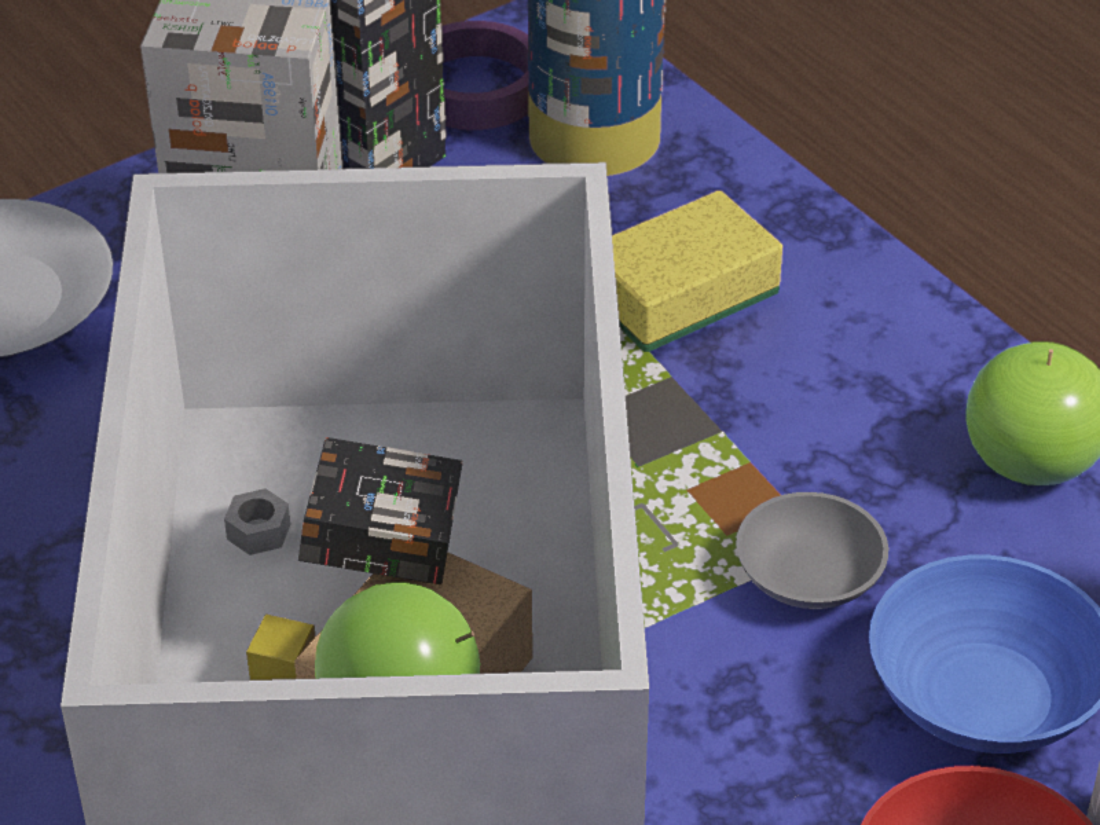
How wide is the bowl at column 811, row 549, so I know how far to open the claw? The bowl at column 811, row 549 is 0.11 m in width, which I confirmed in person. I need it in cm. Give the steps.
Physical size ≈ 11.0 cm, as given
There's nothing to calculate: the width is 11.0 cm.
